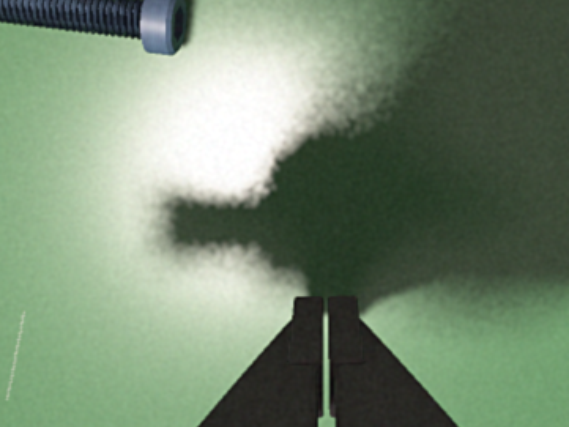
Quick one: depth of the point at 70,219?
Its depth is about 14.4 cm.
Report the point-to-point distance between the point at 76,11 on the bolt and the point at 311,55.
They're about 4.5 cm apart.
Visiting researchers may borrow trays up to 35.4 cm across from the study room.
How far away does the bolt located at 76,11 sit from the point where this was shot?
Roughly 12.2 cm.
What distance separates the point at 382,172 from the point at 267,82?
Looks like 3 cm.
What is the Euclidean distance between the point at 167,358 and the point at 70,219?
About 3.7 cm.
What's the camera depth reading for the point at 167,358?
About 15.1 cm.
